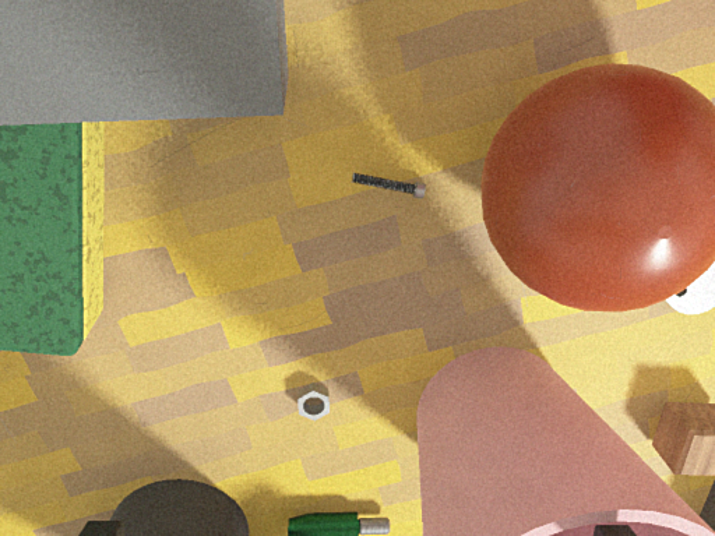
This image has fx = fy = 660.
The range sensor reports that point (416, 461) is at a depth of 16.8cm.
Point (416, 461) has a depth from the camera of 16.8cm.
